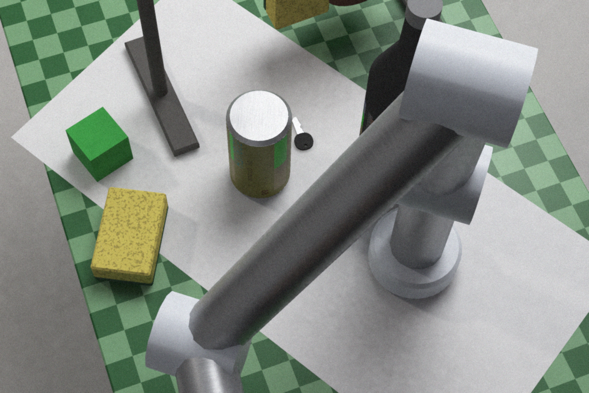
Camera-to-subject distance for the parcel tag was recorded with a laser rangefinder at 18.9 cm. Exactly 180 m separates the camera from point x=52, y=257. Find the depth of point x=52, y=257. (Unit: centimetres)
That 180 m doesn't fit this picture. I'd estimate 178.4 cm.

